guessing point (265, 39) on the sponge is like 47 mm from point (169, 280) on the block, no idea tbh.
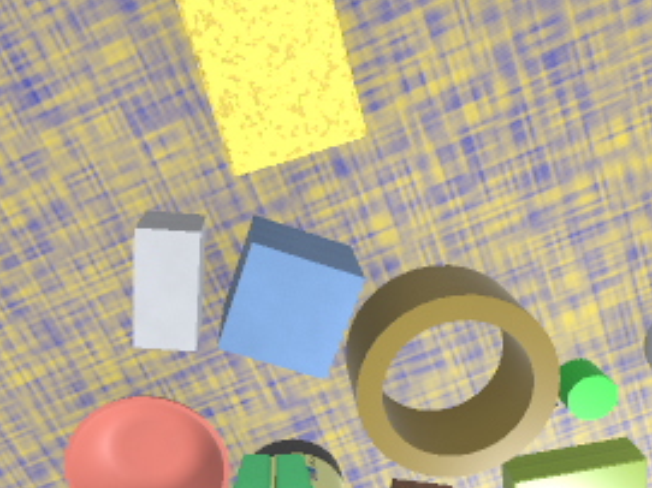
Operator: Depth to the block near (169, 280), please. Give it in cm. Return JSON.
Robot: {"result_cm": 33}
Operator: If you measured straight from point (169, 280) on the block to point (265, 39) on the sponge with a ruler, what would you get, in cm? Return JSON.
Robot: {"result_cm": 11.9}
